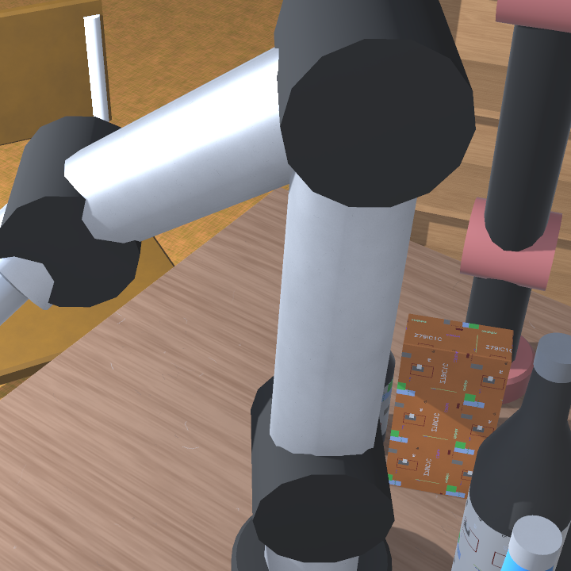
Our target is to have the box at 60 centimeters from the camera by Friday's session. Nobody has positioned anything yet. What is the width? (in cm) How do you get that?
Distance ≈ 88.2 cm
Edges: (395, 399), (498, 416)
Size in pixels = √((498 - 395)² + (416 - 399)²) = 104 px
Focal length ≈ 1030 px
Real size = distance × size in pixels / focal length = 88.2 × 104 / 1030 = 8.9 cm
